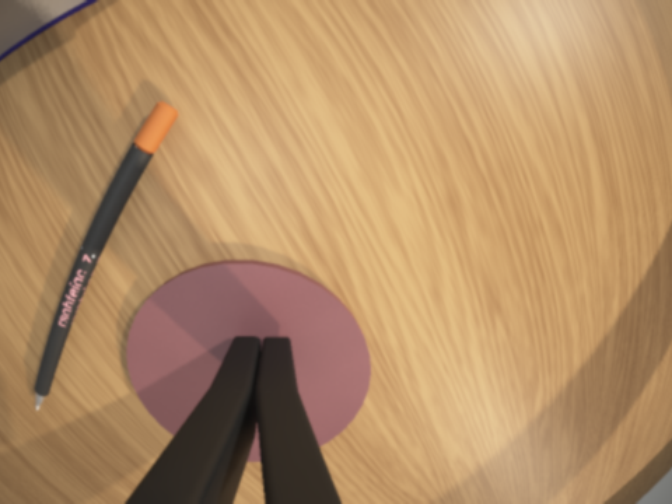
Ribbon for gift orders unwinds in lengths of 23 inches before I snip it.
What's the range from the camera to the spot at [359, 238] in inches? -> 4 inches
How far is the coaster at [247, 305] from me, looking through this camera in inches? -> 4 inches
